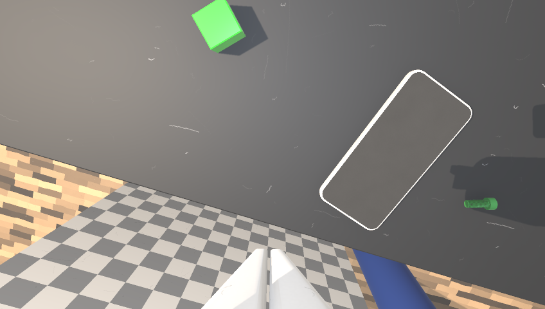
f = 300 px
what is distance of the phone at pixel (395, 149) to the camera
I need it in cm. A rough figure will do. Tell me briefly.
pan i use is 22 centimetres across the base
About 29 centimetres.
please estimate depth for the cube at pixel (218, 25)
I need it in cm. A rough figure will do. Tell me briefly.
Close to 25 centimetres.
